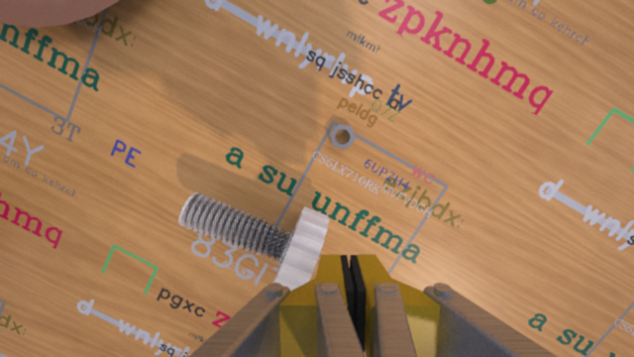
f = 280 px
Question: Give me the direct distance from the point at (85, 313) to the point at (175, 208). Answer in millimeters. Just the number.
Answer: 104

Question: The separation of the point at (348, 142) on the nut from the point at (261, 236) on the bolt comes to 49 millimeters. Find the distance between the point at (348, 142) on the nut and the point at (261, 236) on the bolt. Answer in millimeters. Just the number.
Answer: 49

